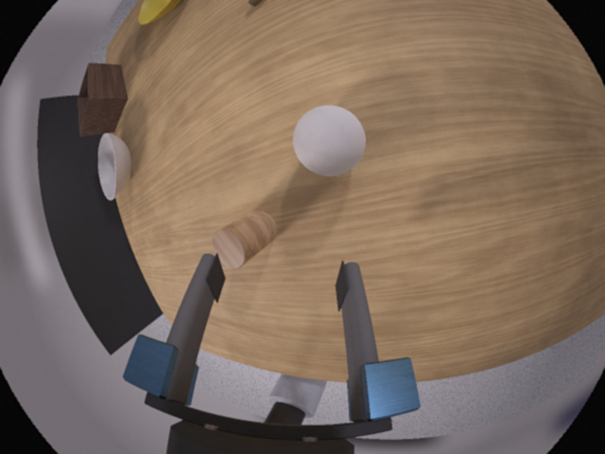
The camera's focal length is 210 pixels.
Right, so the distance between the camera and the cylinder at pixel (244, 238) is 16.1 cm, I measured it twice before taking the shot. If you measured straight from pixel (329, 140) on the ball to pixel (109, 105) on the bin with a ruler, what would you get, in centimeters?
Approximately 42.4 cm.
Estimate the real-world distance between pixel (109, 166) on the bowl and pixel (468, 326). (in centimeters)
Approximately 64.5 cm.
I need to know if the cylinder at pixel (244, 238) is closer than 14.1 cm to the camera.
No.
